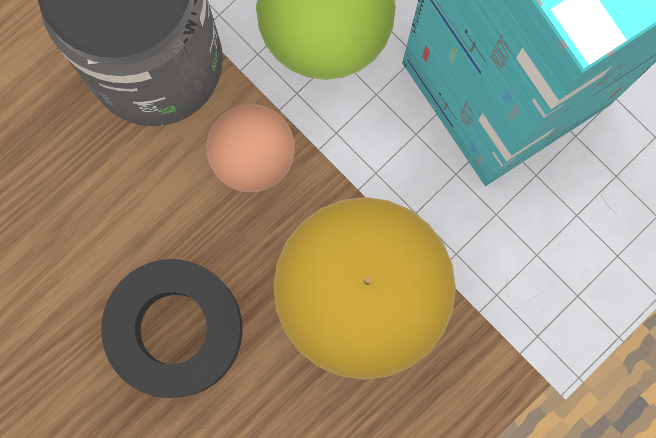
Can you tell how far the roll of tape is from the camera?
556mm
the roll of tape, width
62mm
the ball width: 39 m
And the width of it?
About 39mm, going by the photo. Is 39 m a typo?
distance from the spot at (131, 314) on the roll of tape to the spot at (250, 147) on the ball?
91mm
